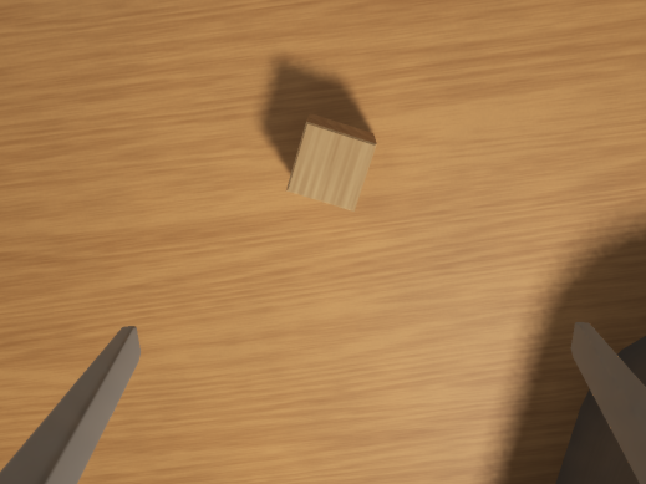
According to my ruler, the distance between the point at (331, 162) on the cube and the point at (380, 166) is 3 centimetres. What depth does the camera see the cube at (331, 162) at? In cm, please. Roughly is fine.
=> 21 centimetres
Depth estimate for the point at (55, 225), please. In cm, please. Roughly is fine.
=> 25 centimetres
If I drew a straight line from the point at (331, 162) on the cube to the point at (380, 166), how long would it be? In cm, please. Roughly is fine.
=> 3 centimetres
